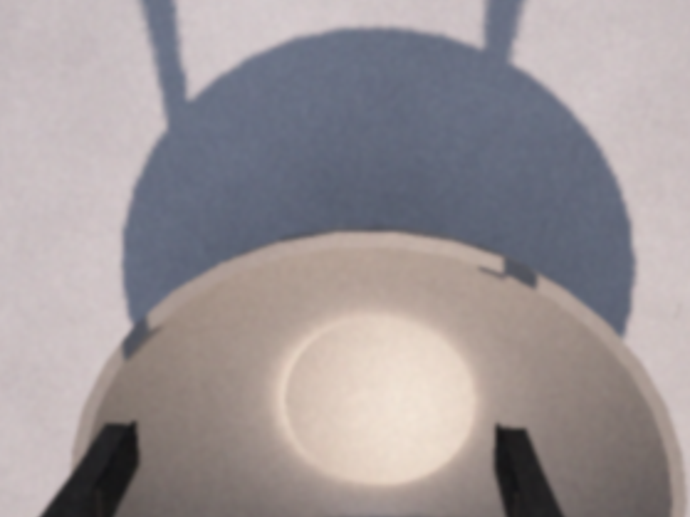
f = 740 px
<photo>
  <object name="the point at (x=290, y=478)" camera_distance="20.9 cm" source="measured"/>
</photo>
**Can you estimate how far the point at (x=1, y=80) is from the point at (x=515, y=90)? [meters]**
About 0.123 m.

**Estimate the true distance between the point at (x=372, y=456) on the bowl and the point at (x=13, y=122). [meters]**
About 0.126 m.

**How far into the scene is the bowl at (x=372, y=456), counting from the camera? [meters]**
About 0.206 m.

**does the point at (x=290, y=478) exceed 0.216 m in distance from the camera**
No.

